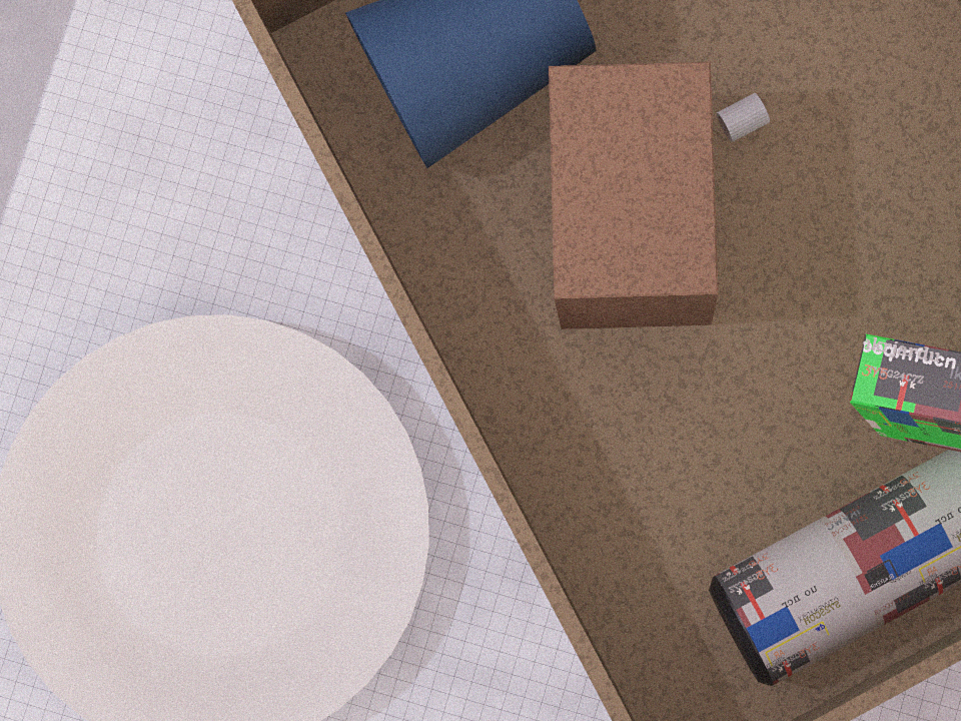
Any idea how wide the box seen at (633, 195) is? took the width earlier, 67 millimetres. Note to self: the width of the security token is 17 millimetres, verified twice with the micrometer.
67 millimetres wide.

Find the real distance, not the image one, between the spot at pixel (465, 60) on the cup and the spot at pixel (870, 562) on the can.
273 millimetres

